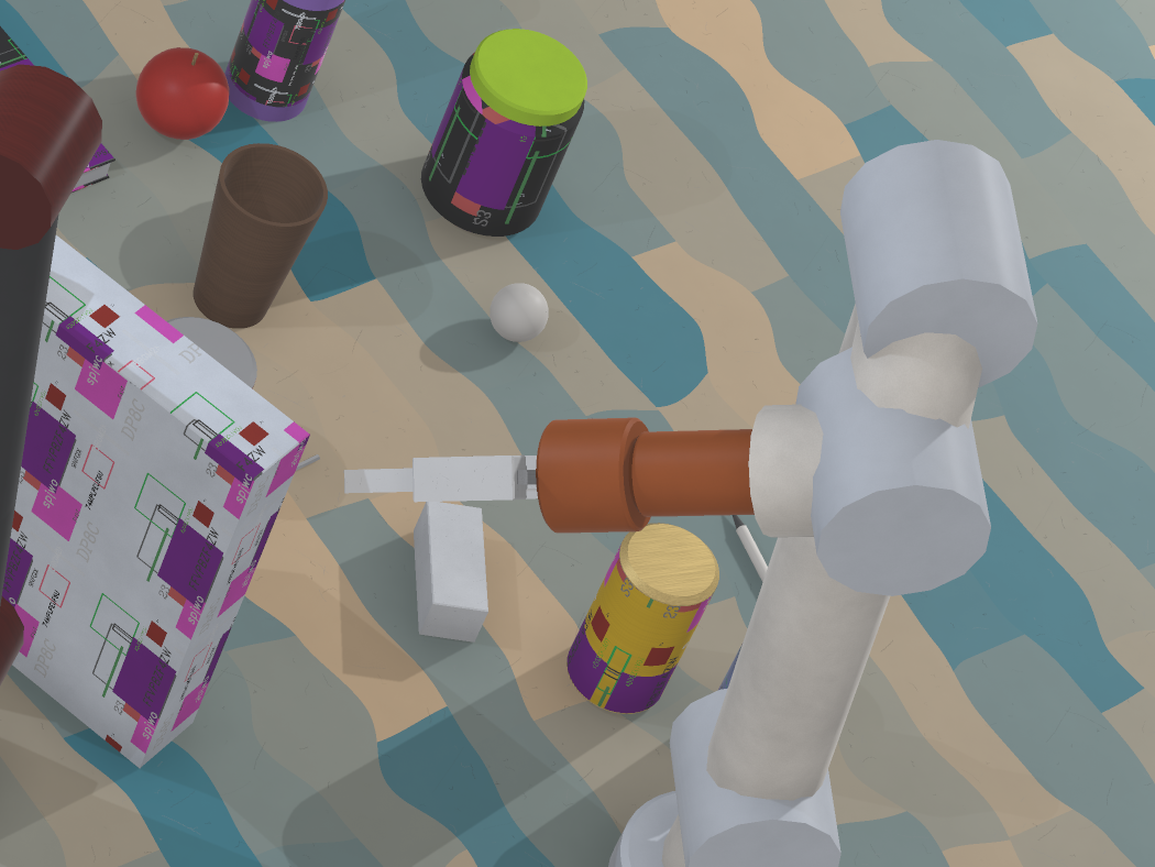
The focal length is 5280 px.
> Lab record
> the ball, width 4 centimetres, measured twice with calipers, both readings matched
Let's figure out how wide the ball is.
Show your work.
Physical size ≈ 4.0 cm, as given
Answer: 4.0 cm
